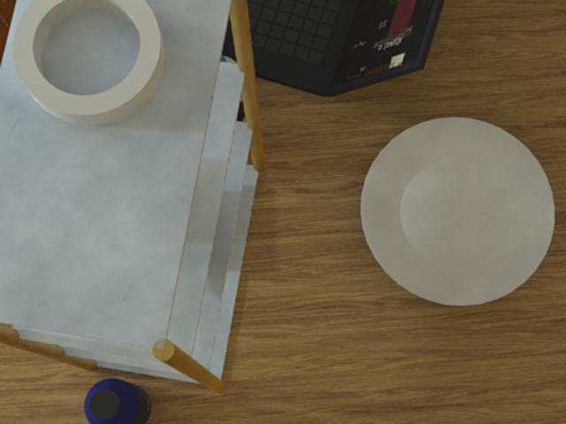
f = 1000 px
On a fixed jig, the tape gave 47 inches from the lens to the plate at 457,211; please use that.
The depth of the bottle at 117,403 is 39.8 inches.
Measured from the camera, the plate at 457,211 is 47 inches away.
